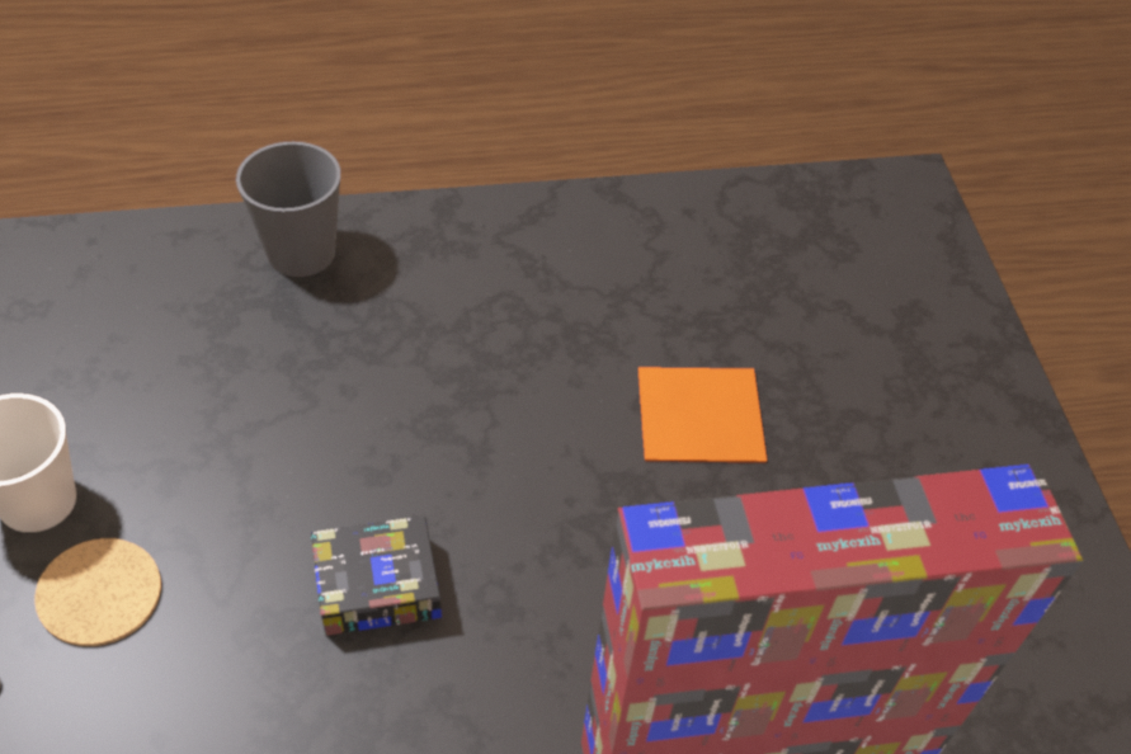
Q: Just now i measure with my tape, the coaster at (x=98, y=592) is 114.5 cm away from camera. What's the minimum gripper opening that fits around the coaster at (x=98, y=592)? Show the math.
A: Depth = 114.5 cm (given)
Endpoints: (41, 620), (154, 564)
Span in the image = sqrt((154 - 41)^2 + (620 - 564)^2) = 126 px
Focal length ≈ 1240 px
Real span = depth * span in the image / focal length = 114.5 * 126 / 1240 = 11.6 cm
